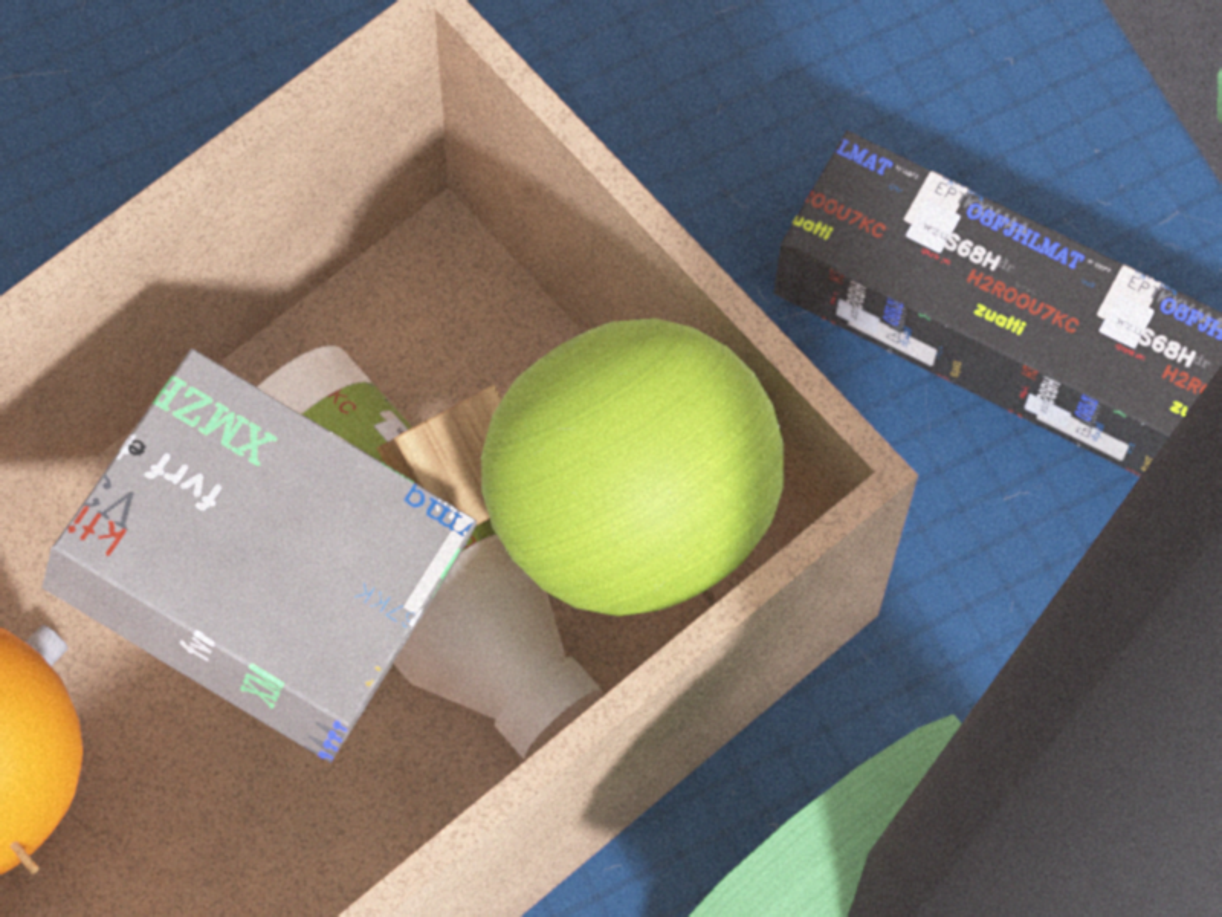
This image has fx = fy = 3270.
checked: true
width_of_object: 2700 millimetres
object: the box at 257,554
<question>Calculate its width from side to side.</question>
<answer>About 92 millimetres, going by the photo. Is 2700 millimetres a typo?</answer>
